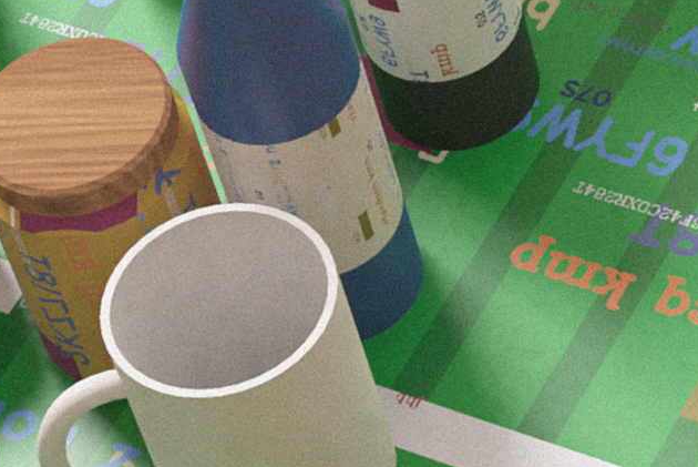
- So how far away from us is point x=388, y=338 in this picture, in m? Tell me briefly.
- I'd say 1.62 m.
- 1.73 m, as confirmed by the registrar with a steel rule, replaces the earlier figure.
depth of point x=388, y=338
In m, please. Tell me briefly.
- The depth is 1.73 m.
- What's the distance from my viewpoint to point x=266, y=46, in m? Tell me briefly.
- 1.61 m.
